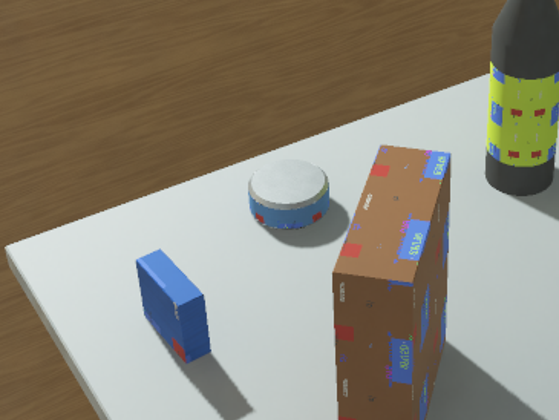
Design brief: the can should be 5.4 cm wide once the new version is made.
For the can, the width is 8.2 cm.
